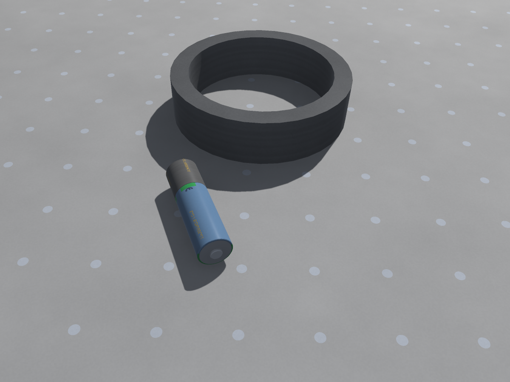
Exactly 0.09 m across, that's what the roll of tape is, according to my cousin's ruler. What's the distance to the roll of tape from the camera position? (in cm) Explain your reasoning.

Actual size = 9.0 cm (as stated)
Edges: (172, 96), (349, 96)
Size in the image = 349 − 172 = 177 px
Focal length ≈ 470 px
Depth = focal length × actual size / size in the image = 470 × 9.0 / 177 = 23.9 cm
